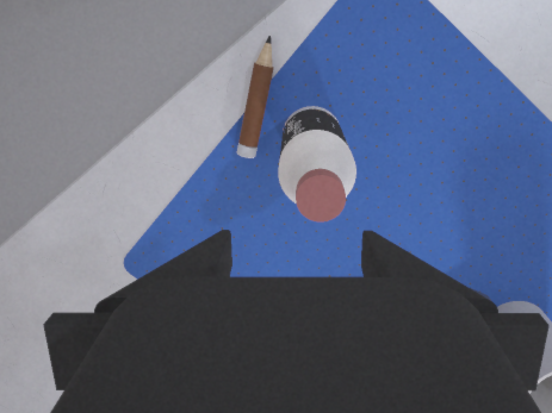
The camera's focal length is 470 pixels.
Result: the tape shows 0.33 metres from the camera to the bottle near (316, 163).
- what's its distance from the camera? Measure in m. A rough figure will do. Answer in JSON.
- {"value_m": 0.33}
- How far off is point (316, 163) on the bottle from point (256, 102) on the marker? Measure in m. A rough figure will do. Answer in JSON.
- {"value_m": 0.15}
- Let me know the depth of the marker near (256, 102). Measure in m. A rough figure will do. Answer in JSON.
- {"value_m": 0.45}
